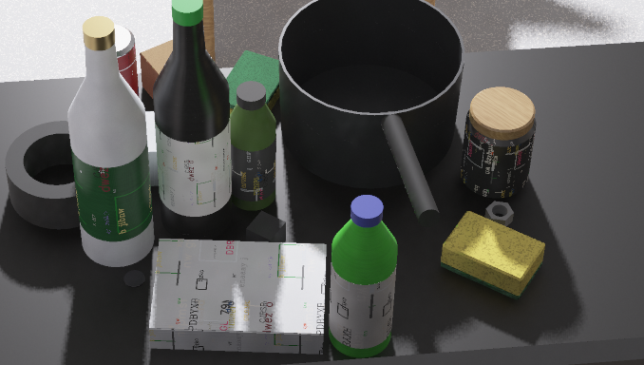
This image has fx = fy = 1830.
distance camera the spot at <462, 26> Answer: Around 3.4 m.
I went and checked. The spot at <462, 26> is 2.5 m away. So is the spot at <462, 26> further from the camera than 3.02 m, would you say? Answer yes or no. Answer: no
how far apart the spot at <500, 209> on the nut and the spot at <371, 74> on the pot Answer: I get 0.18 m.
